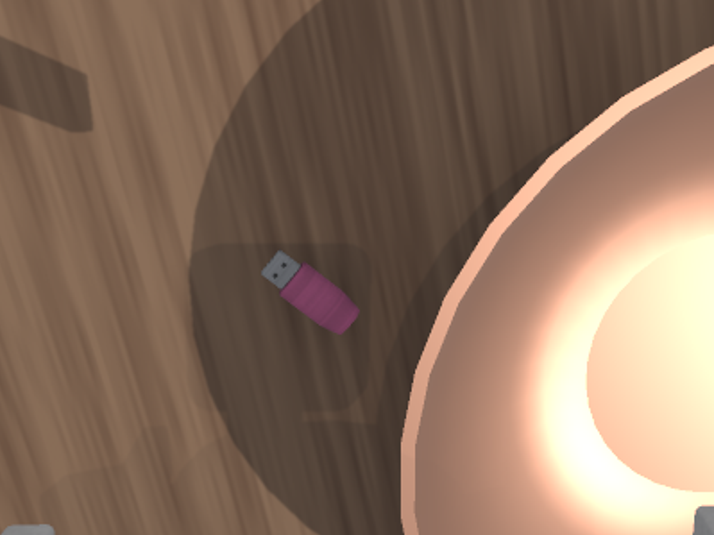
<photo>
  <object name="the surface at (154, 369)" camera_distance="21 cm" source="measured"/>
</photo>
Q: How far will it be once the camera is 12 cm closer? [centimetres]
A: That would be 9 cm.
